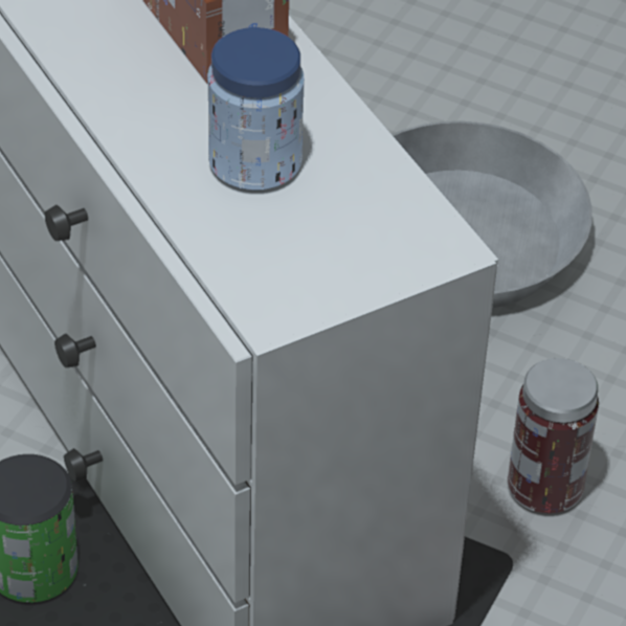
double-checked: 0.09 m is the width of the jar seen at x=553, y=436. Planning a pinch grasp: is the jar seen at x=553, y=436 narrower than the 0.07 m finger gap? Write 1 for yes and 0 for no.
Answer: 0
